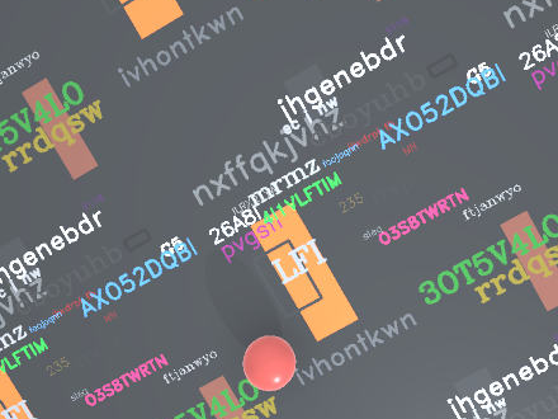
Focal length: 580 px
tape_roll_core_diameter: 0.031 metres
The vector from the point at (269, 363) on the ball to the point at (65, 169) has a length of 0.22 metres.
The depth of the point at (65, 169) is 0.46 metres.
